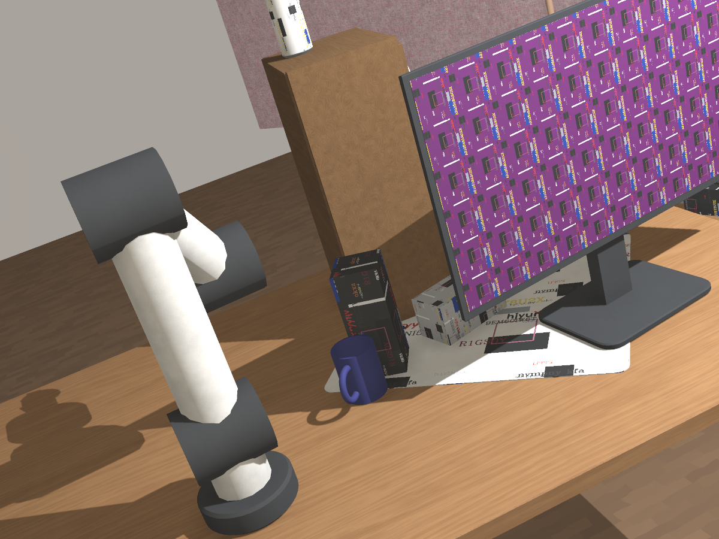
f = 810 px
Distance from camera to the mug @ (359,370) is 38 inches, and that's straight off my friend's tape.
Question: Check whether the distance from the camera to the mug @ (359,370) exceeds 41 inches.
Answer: no

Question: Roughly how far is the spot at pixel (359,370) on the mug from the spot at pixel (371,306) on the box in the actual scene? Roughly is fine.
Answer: ~3 inches

